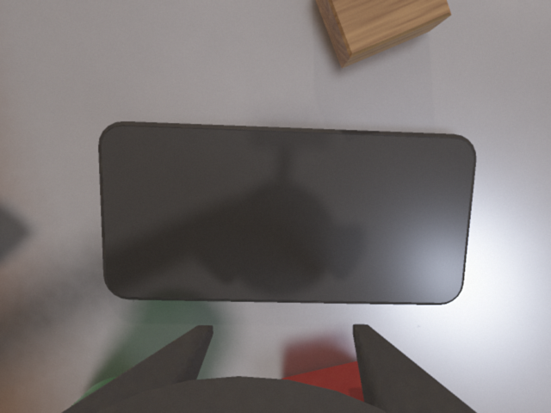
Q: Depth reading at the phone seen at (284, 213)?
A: approximately 17.8 centimetres
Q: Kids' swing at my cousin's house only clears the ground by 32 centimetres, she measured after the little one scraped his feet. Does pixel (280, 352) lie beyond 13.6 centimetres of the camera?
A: yes
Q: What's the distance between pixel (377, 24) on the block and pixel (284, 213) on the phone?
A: approximately 7.9 centimetres
